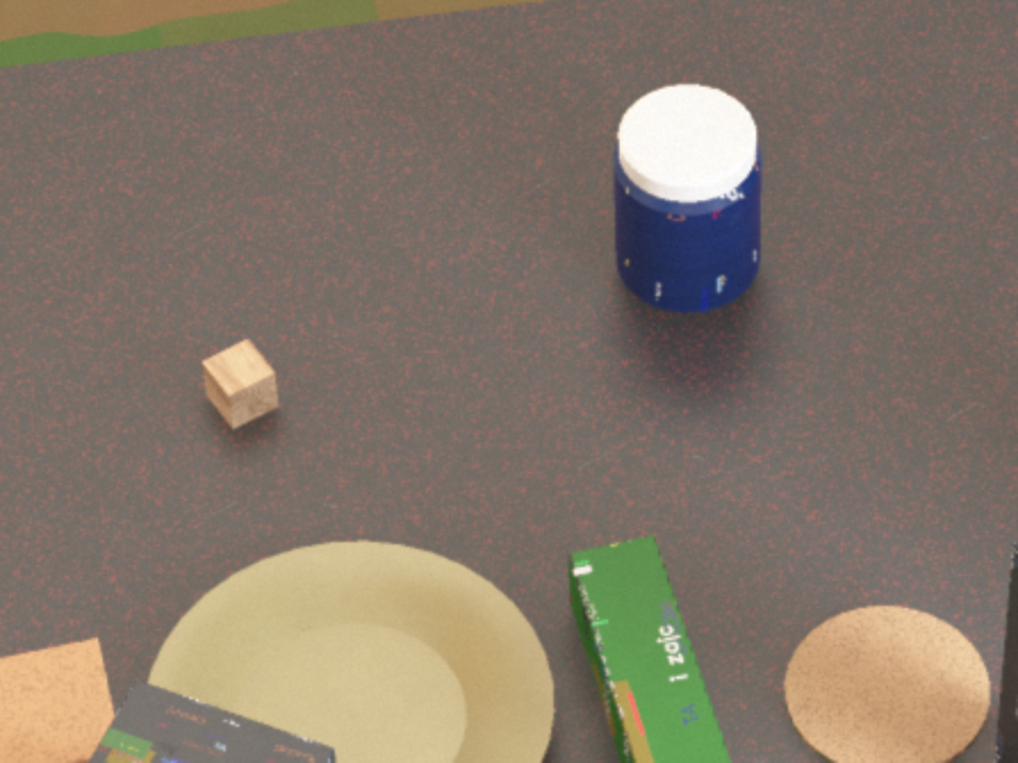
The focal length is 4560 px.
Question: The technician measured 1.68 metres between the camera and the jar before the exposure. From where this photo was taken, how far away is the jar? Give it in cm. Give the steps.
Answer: Depth = 168.0 cm (given)
So the depth is 168.0 cm.
